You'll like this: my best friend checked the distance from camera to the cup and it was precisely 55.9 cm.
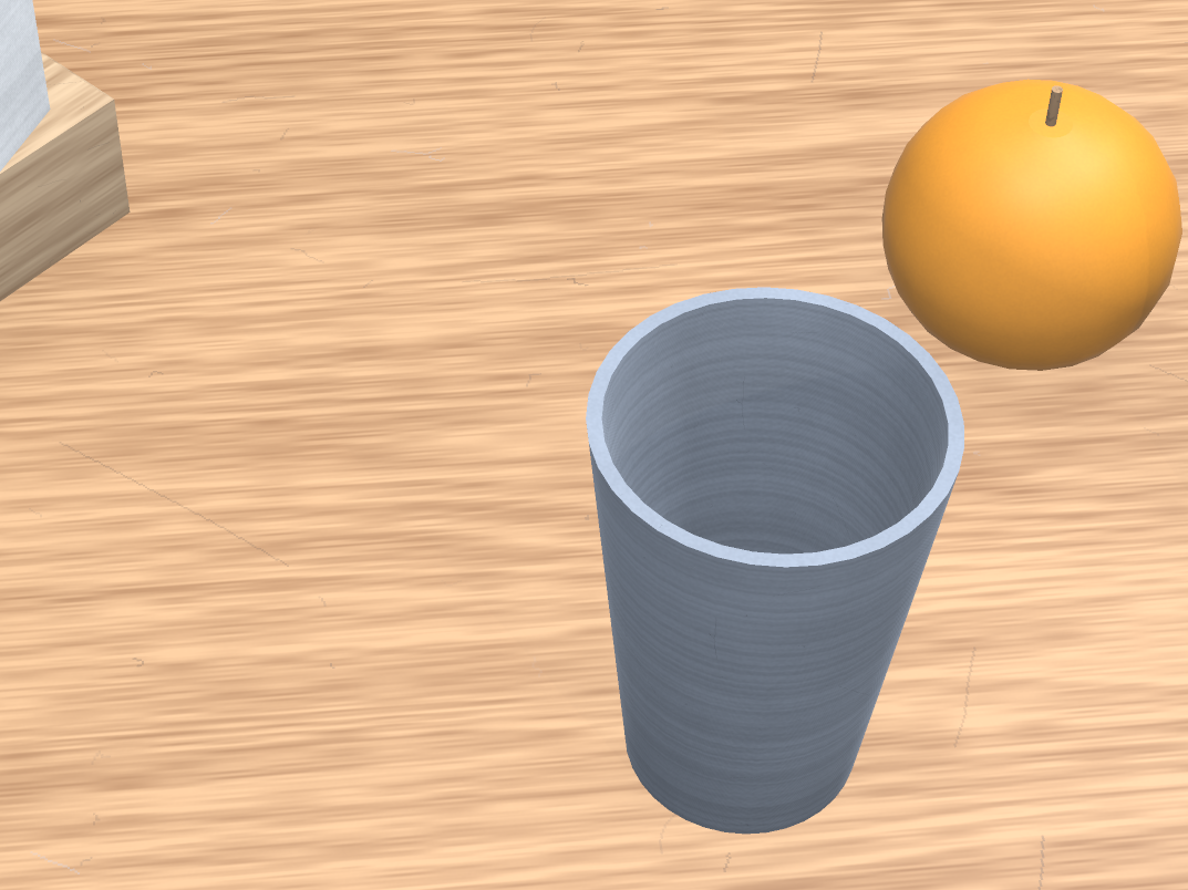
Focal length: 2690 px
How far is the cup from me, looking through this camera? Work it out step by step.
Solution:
Depth ≈ 55.9 cm (as stated)
No estimate is needed, so the answer is 55.9 cm.
